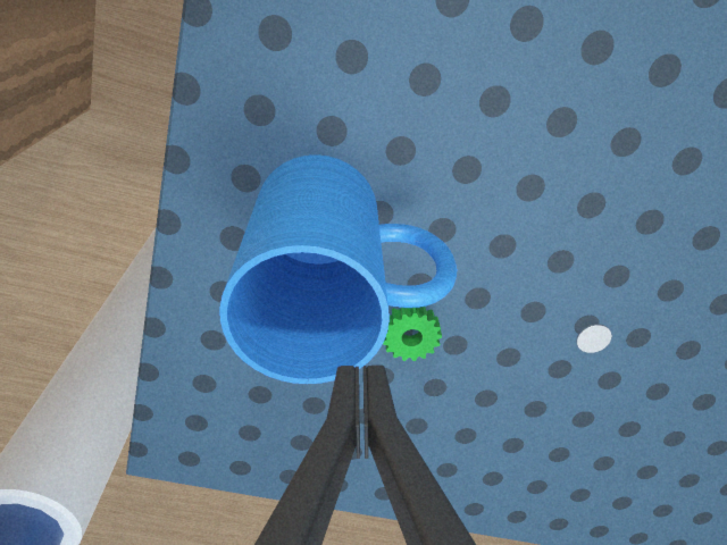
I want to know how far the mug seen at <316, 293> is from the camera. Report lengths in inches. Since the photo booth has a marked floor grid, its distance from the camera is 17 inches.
17
